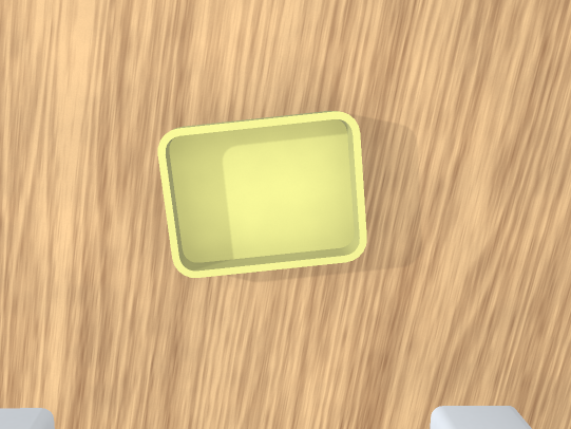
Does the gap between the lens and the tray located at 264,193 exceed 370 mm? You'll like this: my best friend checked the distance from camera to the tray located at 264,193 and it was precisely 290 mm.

nope

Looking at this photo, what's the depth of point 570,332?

318 mm

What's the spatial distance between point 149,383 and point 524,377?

199 mm

